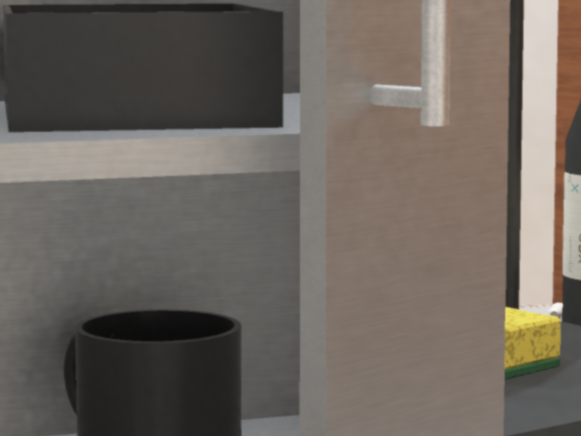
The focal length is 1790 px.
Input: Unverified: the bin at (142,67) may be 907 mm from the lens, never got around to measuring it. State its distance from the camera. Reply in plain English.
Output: The camera sees the bin at (142,67) at a depth of 766 mm.
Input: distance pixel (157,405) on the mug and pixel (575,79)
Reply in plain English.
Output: The segment joining pixel (157,405) on the mug and pixel (575,79) has a length of 4507 mm.
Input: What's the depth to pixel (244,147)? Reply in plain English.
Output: Along the camera's viewing axis, pixel (244,147) is 749 mm out.
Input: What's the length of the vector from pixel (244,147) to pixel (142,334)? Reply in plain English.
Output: The vector from pixel (244,147) to pixel (142,334) has a length of 185 mm.
